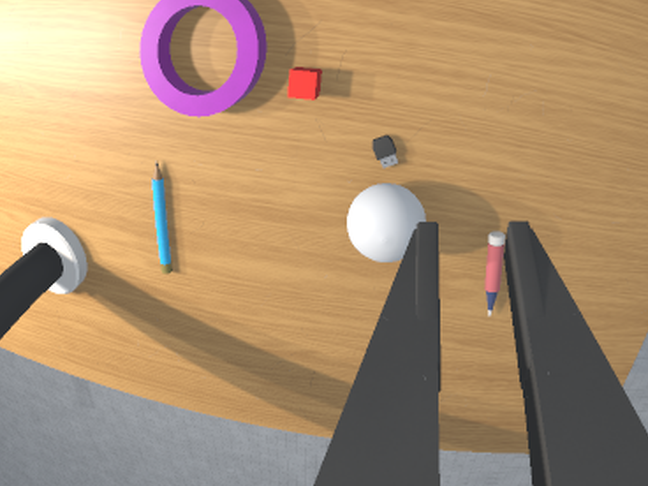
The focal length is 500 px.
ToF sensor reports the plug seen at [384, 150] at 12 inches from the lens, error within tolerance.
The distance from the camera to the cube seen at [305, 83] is 11 inches.
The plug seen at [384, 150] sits 12 inches from the camera.
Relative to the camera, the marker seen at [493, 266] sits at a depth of 13 inches.
